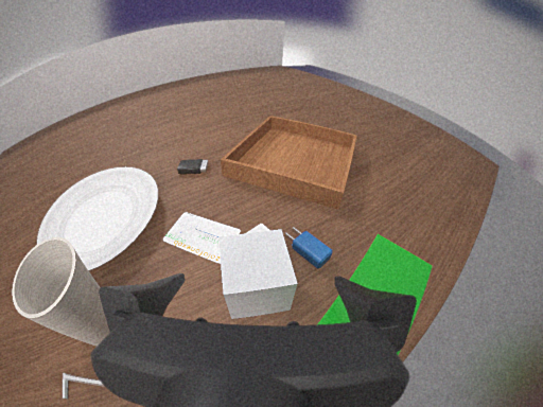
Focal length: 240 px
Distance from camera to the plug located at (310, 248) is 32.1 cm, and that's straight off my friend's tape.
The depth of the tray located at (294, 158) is 52.3 cm.
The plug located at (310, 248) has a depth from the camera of 32.1 cm.
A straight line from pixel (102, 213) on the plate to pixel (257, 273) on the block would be 34.4 cm long.
